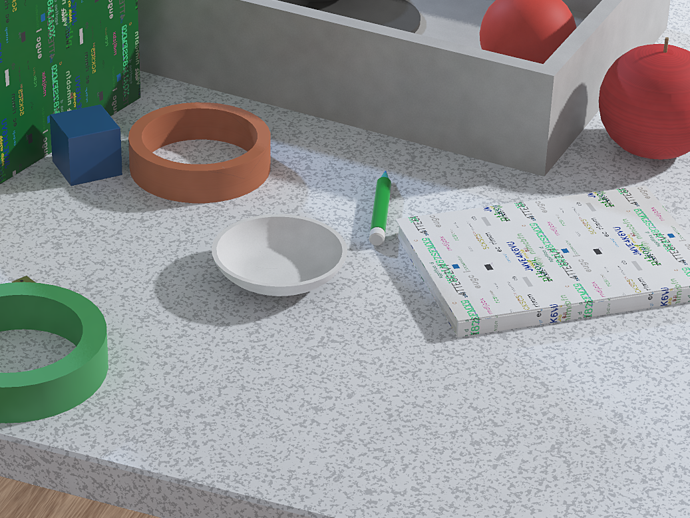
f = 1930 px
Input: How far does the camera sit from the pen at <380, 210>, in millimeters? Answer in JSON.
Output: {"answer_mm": 1225}
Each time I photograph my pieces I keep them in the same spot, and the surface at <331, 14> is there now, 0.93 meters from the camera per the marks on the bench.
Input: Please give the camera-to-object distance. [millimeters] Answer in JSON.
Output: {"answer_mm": 930}
